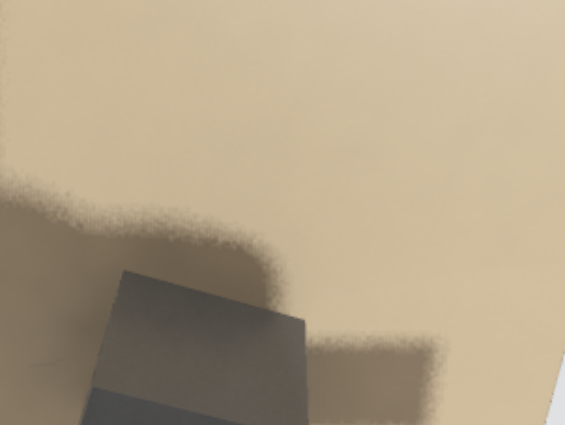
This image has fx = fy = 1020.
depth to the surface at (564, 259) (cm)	14.3
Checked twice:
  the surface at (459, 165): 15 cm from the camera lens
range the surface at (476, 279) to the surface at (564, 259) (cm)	1.4
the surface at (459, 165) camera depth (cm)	15
